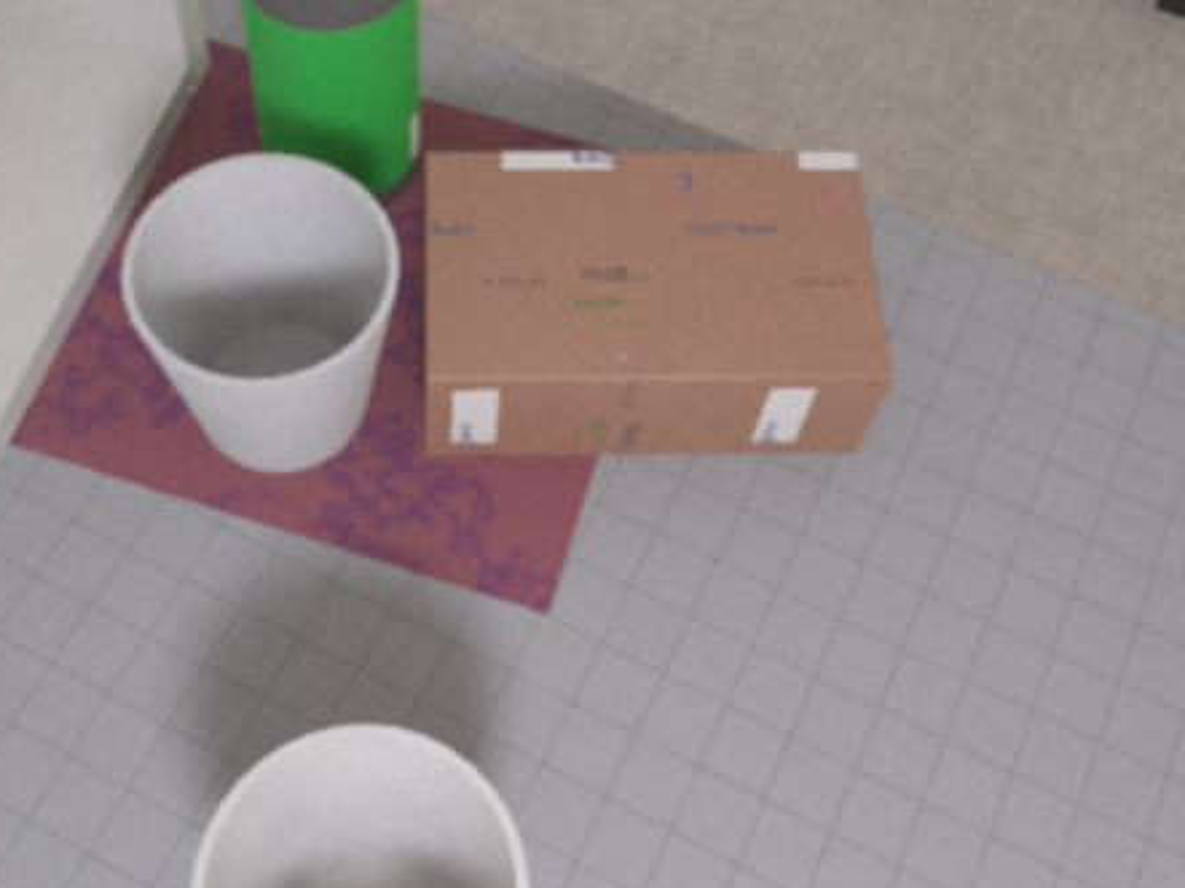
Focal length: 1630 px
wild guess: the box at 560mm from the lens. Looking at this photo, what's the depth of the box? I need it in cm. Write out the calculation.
Real size: about 10.9 cm
Endpoints: (659, 154), (659, 452)
Size in the image = 452 - 154 = 298 px
Distance = focal length * real size / size in the image = 1630 * 10.9 / 298 = 59.6 cm
